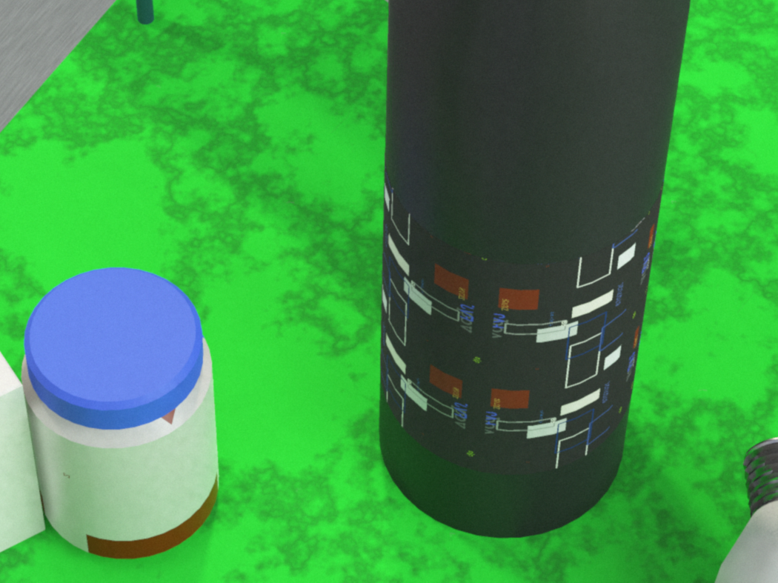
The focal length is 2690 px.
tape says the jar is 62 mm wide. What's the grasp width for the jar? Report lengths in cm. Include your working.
Real size ~ 6.2 cm (as stated)
Answer: 6.2 cm
